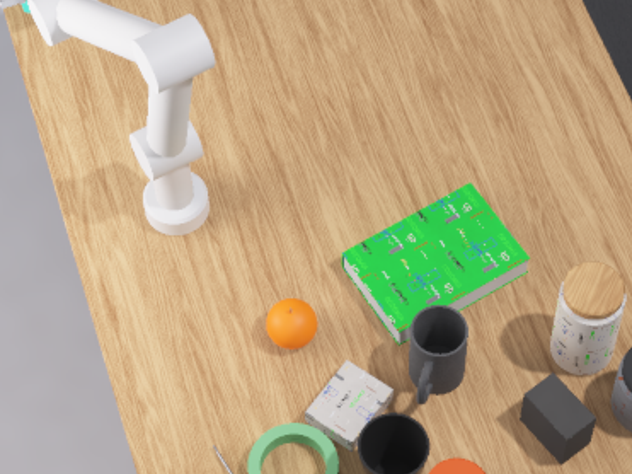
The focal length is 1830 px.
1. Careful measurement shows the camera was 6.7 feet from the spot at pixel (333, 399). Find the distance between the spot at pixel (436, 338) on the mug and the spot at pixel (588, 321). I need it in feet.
From the spot at pixel (436, 338) on the mug to the spot at pixel (588, 321) it is 0.6 feet.
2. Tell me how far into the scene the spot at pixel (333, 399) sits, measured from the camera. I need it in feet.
The camera is separated from the spot at pixel (333, 399) by 6.7 feet.
